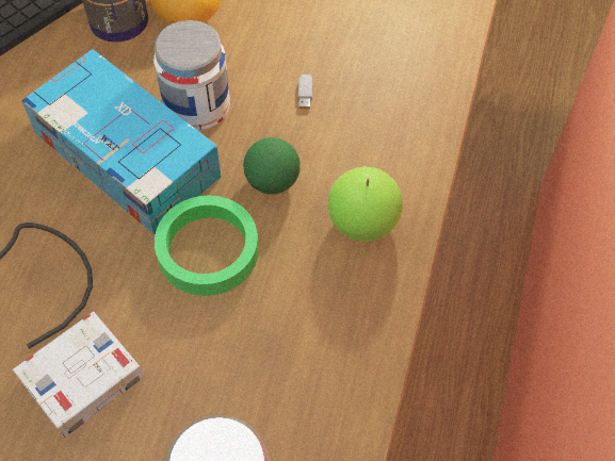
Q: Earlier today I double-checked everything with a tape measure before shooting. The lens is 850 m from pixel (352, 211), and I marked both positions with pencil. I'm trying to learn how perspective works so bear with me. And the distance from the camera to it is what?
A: About 846 millimeters, going by the photo. Is 850 m a typo?
